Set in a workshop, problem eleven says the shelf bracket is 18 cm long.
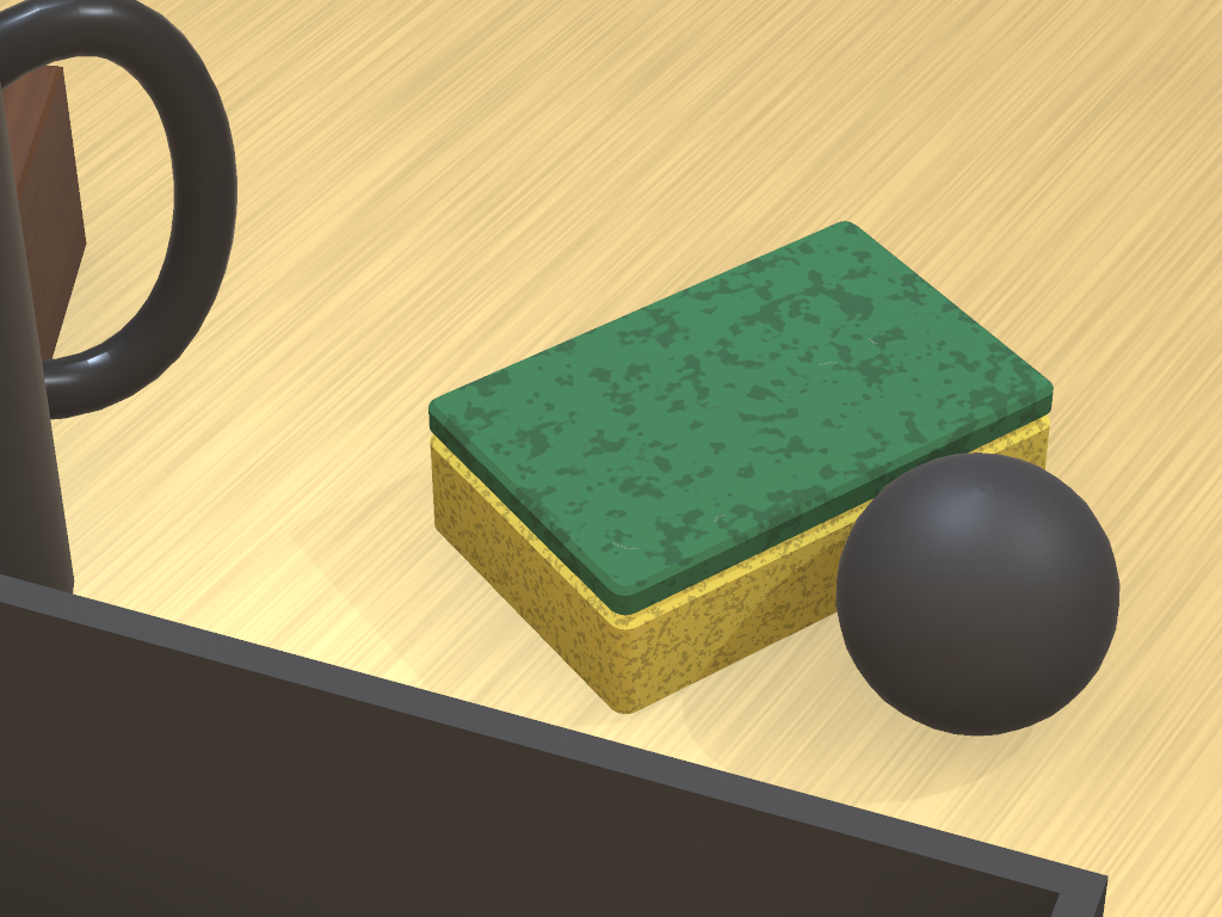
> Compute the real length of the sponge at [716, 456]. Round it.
9 cm
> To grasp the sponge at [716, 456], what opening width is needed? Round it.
6 cm
